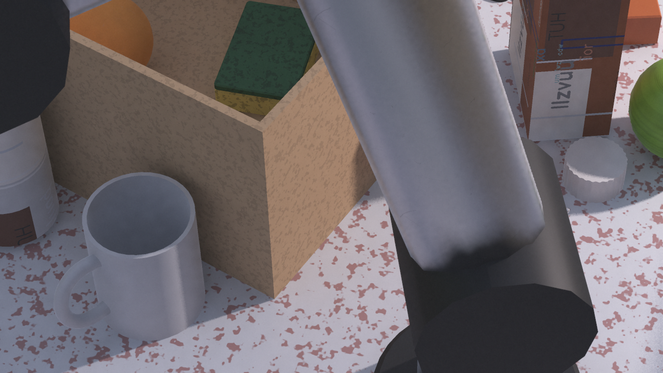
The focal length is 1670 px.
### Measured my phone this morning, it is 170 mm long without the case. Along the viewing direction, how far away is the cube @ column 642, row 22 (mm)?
1298 mm.

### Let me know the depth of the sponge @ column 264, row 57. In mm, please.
1273 mm.

